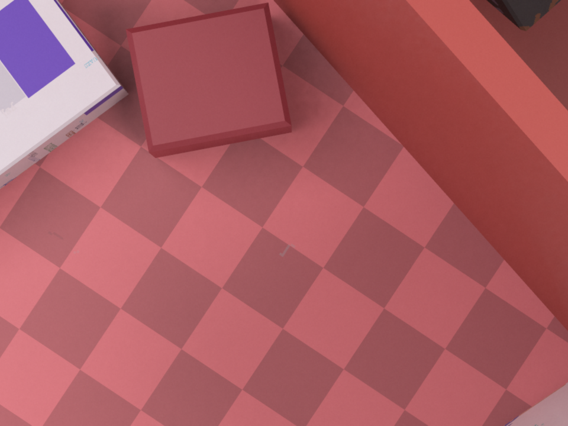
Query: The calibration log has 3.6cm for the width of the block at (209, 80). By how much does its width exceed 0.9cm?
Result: 2.7cm.
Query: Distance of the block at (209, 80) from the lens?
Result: ~55.9cm.
